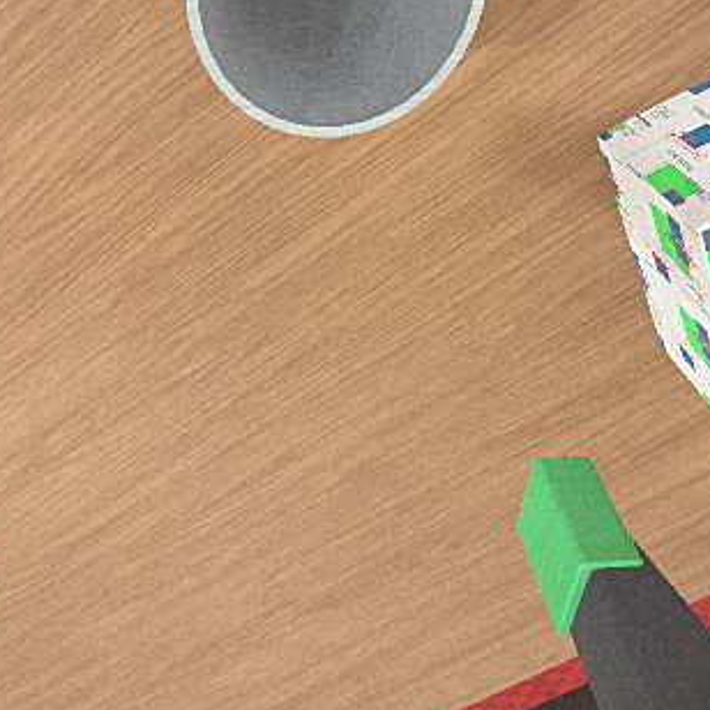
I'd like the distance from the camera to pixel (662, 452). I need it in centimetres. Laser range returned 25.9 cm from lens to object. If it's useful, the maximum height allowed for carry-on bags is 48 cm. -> 25.9
